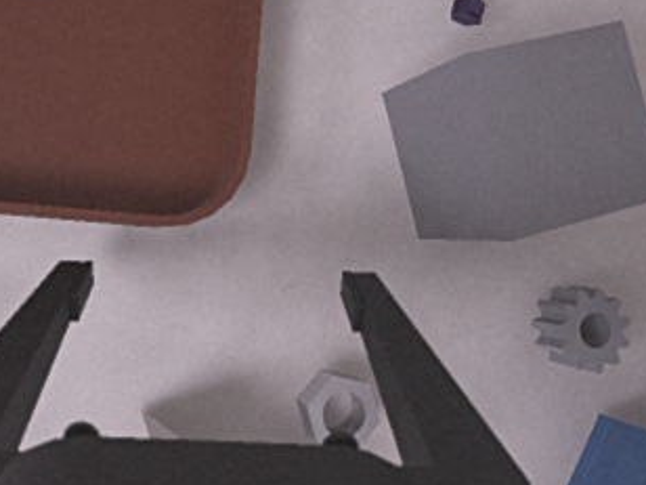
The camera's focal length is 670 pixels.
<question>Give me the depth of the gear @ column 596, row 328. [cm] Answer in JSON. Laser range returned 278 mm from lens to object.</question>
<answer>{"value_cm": 27.8}</answer>
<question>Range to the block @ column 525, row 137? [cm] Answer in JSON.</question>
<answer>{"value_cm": 21}</answer>
